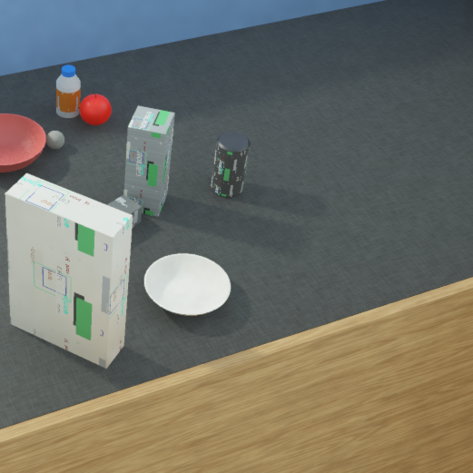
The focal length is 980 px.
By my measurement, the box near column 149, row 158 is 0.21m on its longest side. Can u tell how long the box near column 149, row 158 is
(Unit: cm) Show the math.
Real size = 21.0 cm, as given
Answer: 21.0 cm
